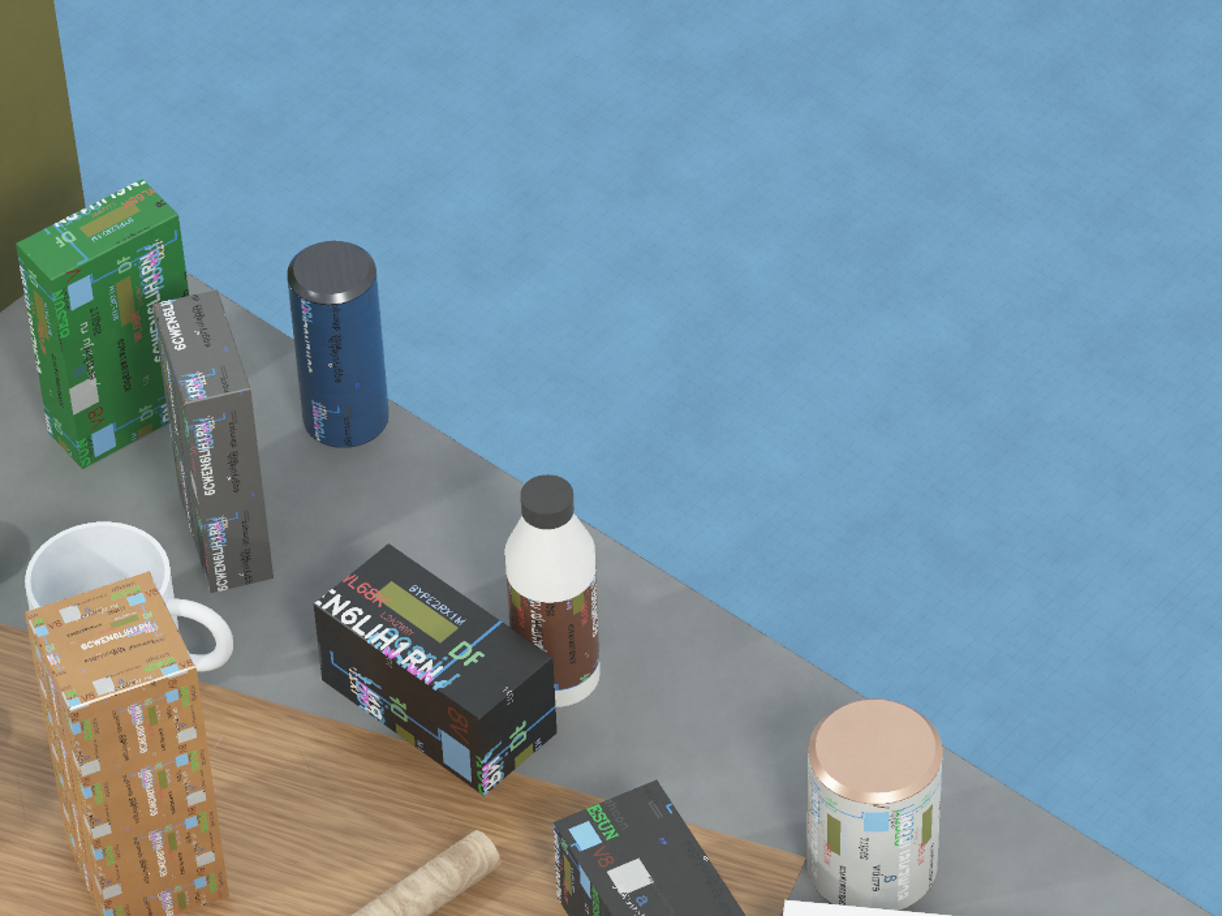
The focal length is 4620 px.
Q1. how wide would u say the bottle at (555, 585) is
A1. 0.05 m

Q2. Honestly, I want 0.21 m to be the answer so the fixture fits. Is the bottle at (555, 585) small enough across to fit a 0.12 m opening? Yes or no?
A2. yes

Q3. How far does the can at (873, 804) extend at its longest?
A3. 0.12 m

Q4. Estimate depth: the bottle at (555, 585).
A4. 2.62 m

